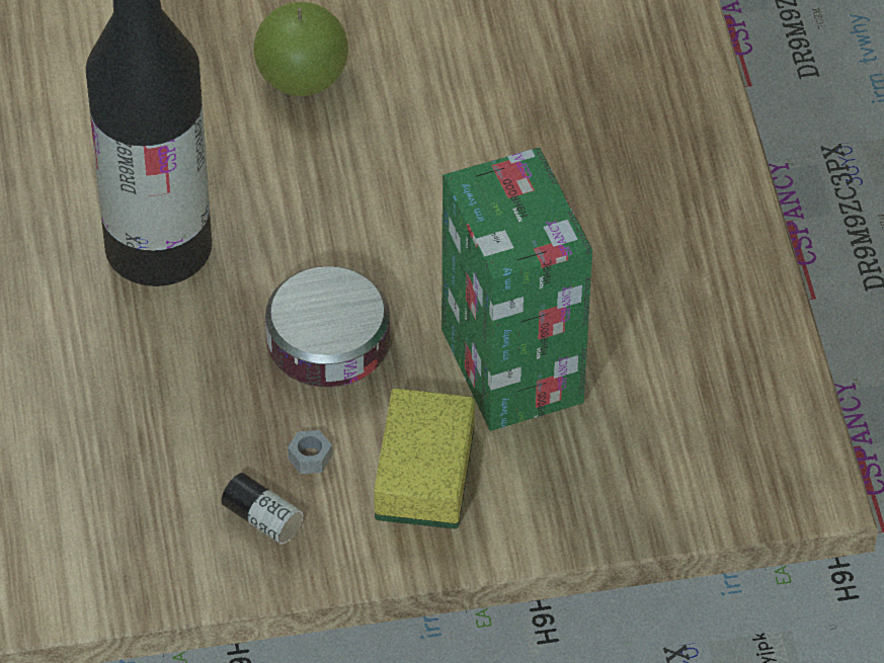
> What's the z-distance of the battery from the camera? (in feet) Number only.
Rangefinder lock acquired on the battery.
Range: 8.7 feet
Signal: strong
8.7
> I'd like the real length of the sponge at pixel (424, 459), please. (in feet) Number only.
0.3
